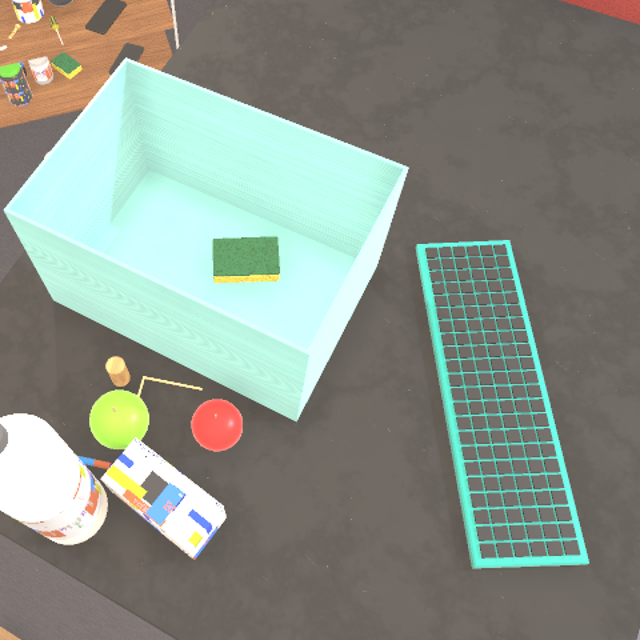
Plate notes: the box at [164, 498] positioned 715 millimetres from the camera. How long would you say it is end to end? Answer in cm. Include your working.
Depth ≈ 71.5 cm (from the question)
Opposite edges: (118, 458), (211, 535)
Span in pixels = sqrt((211 - 118)^2 + (535 - 458)^2) = 121 px
Focal length ≈ 690 px
Actual span = depth * span in pixels / focal length = 71.5 * 121 / 690 = 12.5 cm
